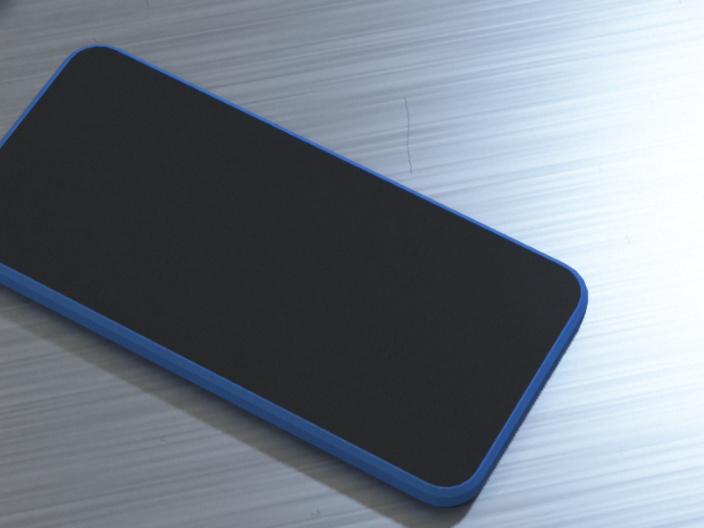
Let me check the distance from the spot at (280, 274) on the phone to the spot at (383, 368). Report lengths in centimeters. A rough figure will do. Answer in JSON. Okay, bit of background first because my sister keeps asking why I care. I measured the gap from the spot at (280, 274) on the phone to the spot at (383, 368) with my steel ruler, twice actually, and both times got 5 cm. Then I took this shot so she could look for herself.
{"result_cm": 5}

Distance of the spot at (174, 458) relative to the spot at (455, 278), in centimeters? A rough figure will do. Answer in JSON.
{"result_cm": 11}

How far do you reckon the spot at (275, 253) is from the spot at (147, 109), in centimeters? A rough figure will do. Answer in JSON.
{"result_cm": 7}

